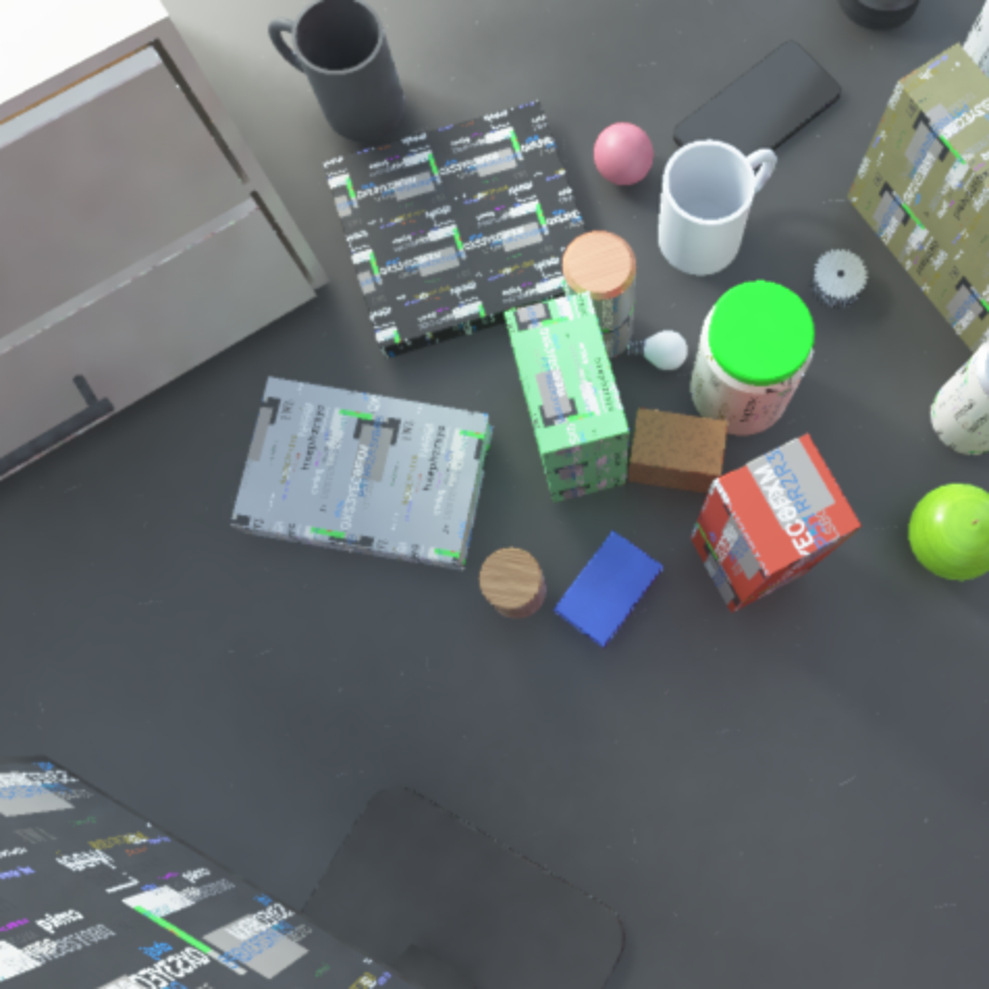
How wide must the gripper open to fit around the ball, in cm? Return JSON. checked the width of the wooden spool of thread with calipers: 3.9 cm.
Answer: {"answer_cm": 4.7}
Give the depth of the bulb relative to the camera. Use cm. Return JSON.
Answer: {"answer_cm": 86.1}
